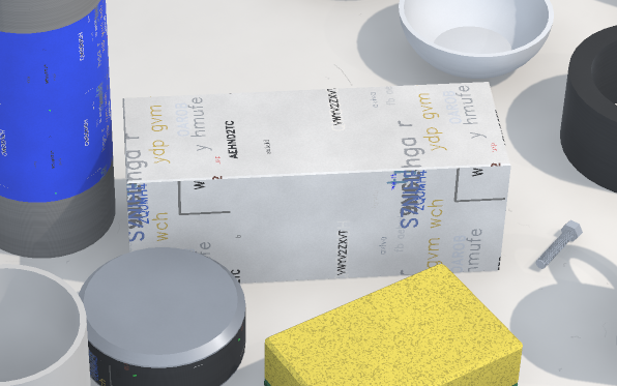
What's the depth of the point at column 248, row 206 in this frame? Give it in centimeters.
around 106.8 cm
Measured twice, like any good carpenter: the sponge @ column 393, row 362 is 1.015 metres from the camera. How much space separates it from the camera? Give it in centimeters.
101.5 cm
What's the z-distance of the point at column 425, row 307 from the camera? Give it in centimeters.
around 104.4 cm
